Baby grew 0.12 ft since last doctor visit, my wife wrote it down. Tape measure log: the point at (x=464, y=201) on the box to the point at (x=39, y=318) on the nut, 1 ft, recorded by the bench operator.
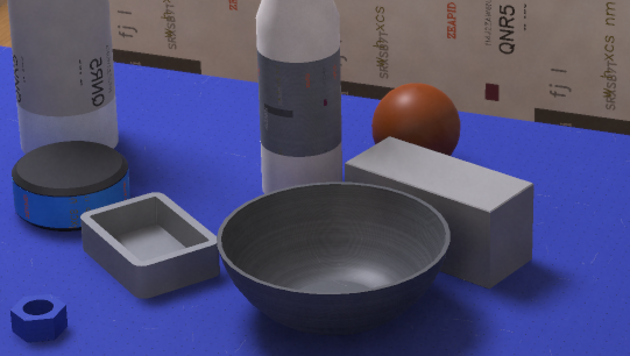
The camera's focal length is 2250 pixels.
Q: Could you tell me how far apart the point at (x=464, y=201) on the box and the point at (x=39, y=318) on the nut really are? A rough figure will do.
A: 1 ft.
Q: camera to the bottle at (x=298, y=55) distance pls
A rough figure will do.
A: 5 ft.
